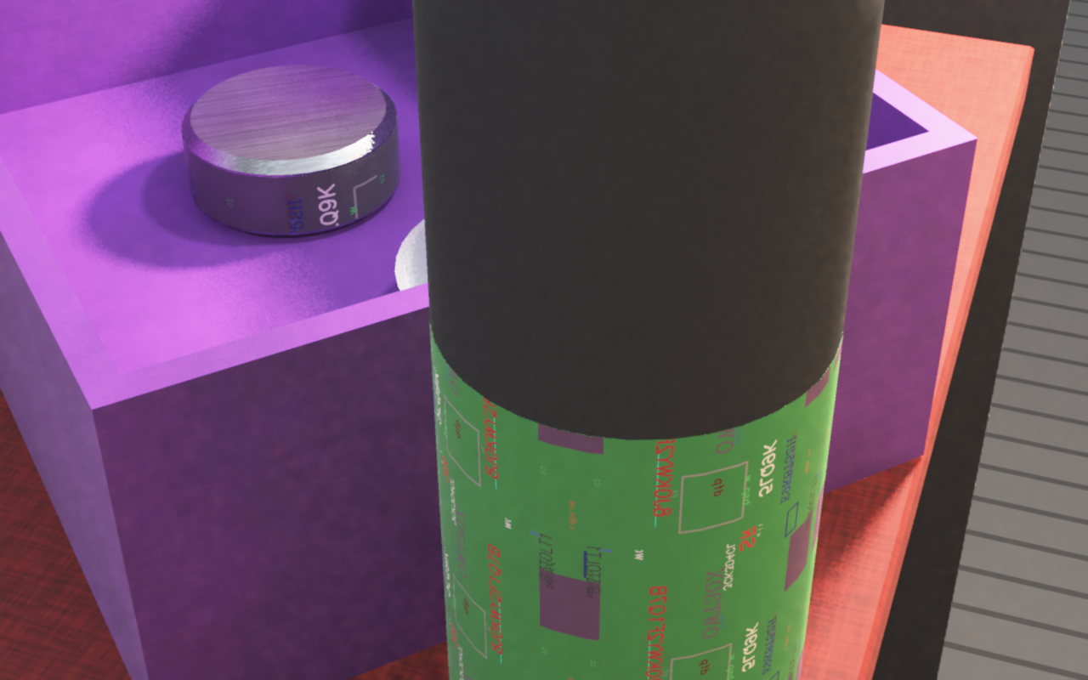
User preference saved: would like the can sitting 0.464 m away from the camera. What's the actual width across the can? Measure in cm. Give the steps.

Distance from the camera ≈ 66.3 cm
Opposite edges: (185, 162), (398, 140)
Size in pixels = √((398 − 185)² + (162 − 140)²) = 214 px
Focal length ≈ 1700 px
Real size = distance from the camera × size in pixels / focal length = 66.3 × 214 / 1700 = 8.3 cm
